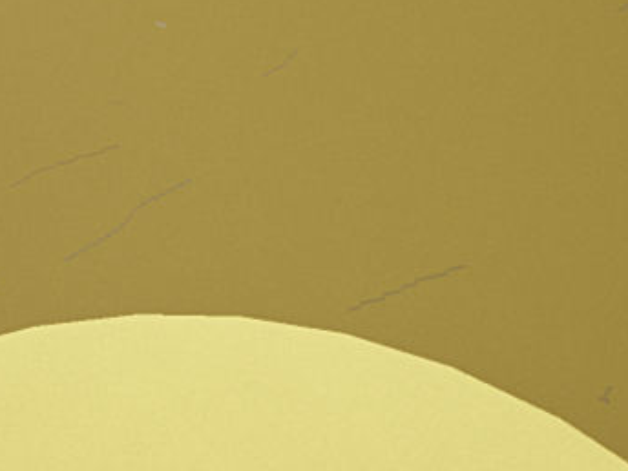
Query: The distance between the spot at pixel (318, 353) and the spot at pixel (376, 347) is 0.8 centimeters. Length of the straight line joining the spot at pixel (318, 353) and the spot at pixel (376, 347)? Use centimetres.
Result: 0.8 centimeters.
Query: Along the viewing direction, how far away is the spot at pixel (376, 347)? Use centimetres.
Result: 12.4 centimeters.
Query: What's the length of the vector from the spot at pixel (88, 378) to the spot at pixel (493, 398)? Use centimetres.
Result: 5.5 centimeters.
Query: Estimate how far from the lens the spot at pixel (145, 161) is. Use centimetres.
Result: 17.2 centimeters.
